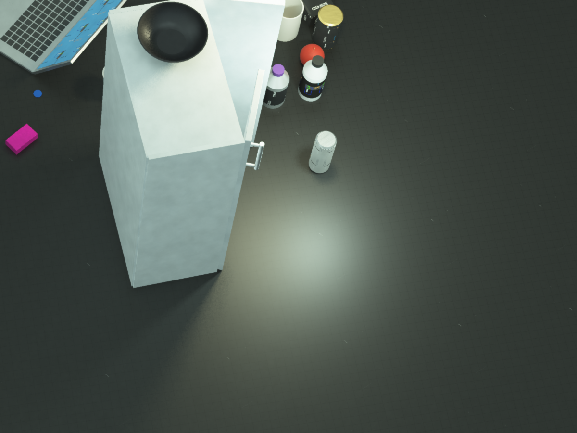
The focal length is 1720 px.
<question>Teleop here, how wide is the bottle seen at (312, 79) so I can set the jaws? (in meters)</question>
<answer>0.06 m</answer>
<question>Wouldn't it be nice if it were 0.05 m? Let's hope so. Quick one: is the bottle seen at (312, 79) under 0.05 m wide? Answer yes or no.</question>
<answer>No.</answer>
